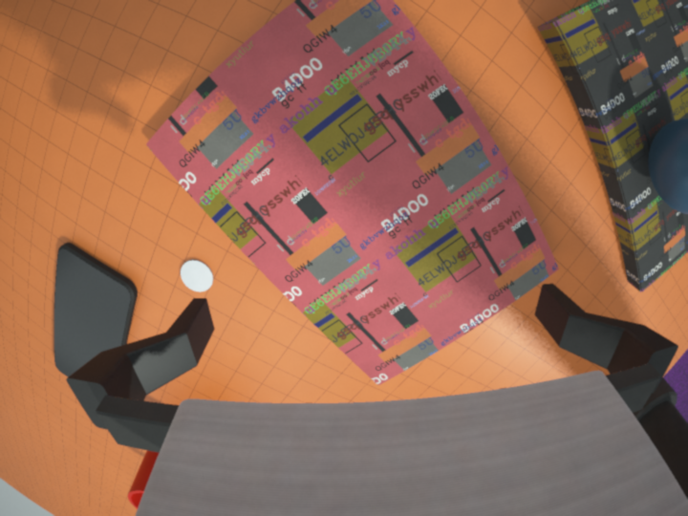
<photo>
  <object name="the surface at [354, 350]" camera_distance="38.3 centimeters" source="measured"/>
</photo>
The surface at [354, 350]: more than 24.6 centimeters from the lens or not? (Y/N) Y
